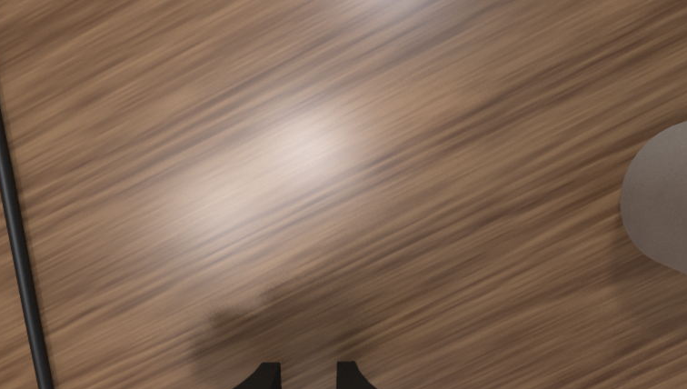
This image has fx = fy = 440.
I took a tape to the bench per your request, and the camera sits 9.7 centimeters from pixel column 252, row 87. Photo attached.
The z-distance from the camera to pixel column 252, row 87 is 9.7 centimeters.
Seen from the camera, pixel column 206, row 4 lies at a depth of 9.5 centimeters.
